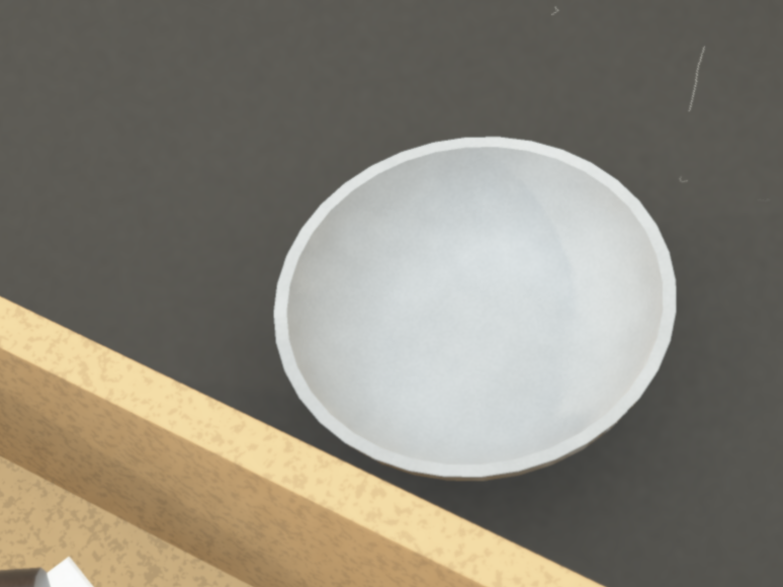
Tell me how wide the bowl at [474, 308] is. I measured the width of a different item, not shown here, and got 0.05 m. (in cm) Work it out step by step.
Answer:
Depth ≈ 42.6 cm
Opposite edges: (274, 309), (675, 309)
Apparent span = 675 - 274 = 401 px
Focal length ≈ 1820 px
True span = depth · apparent span / focal length = 42.6 · 401 / 1820 = 9.4 cm
